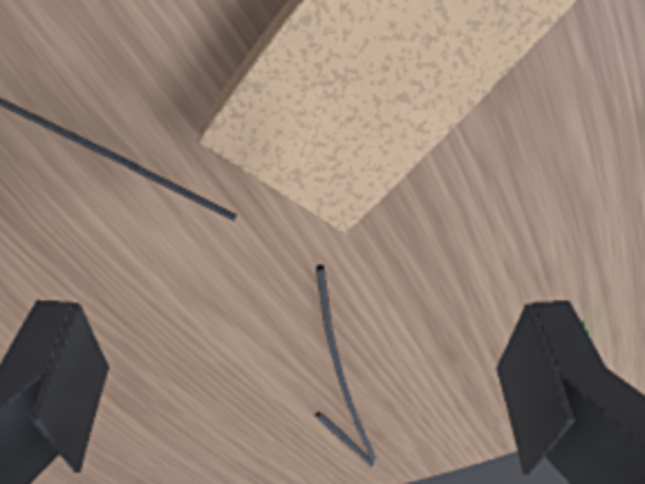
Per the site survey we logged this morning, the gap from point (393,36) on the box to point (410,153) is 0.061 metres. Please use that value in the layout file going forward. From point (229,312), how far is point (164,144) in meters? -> 0.157 metres.
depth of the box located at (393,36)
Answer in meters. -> 0.21 metres.
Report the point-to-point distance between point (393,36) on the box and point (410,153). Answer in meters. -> 0.061 metres.
